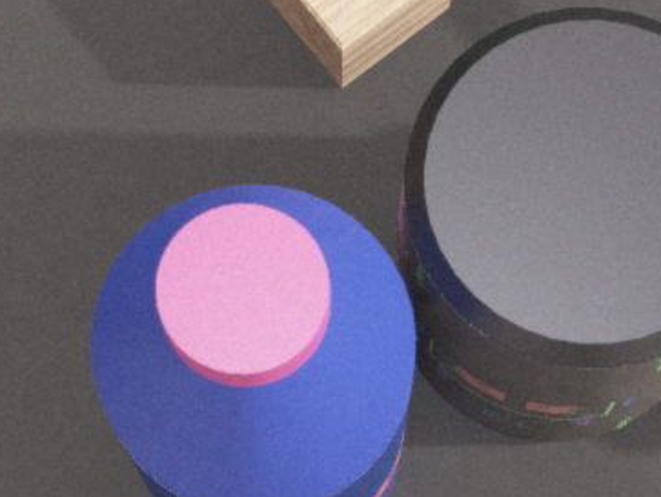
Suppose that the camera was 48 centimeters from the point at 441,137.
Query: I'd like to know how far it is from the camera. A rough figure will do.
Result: 48 centimeters
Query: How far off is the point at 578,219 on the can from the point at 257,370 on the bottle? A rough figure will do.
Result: 9 centimeters
